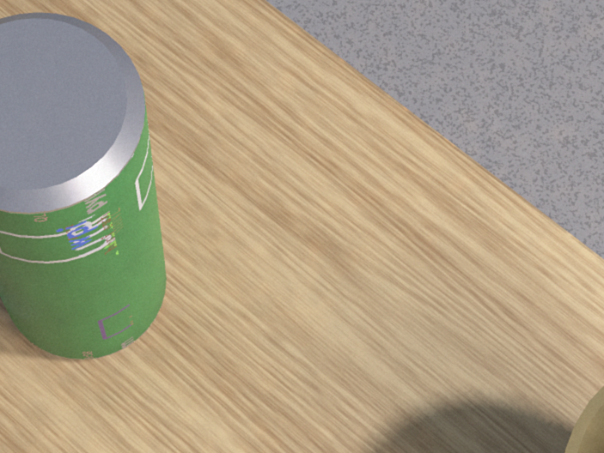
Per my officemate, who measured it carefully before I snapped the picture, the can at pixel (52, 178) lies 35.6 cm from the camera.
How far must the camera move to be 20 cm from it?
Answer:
15.6 cm
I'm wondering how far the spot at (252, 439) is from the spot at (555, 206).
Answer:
about 105.4 cm
